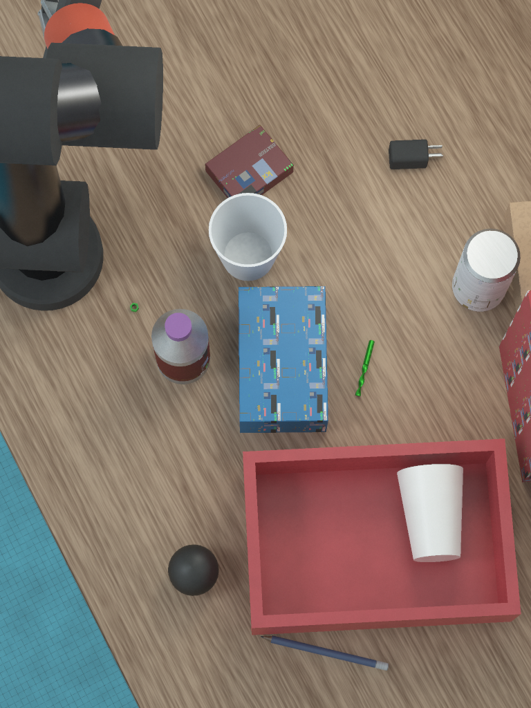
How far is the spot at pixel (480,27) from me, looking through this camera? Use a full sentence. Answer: The distance from the camera to the spot at pixel (480,27) is 7 ft.
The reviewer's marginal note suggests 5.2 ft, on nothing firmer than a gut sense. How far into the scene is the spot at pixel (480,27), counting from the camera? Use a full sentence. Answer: The camera sees the spot at pixel (480,27) at a depth of 7 ft.
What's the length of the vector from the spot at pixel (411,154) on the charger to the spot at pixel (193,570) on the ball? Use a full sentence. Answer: A straight line from the spot at pixel (411,154) on the charger to the spot at pixel (193,570) on the ball would be 1.9 ft long.
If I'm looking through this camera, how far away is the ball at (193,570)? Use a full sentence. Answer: Measured from the camera, the ball at (193,570) is 6.2 ft away.
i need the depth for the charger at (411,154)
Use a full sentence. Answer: Relative to the camera, the charger at (411,154) sits at a depth of 6.7 ft.
